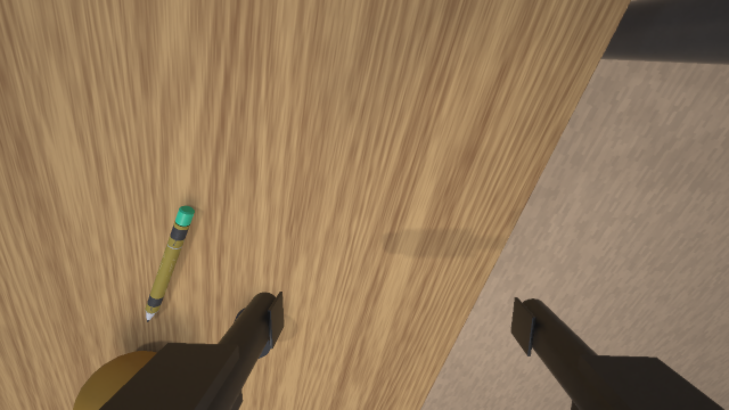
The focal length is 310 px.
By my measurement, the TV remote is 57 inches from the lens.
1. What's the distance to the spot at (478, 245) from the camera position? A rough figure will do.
9 inches
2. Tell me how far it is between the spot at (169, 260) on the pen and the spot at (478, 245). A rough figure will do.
9 inches
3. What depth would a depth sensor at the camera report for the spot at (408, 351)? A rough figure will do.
11 inches
